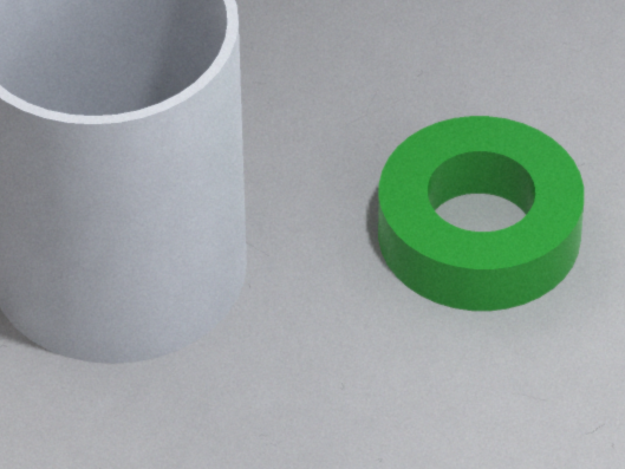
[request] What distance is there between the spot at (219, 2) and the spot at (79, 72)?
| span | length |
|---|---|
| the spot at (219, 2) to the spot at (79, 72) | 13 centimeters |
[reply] 13 centimeters.
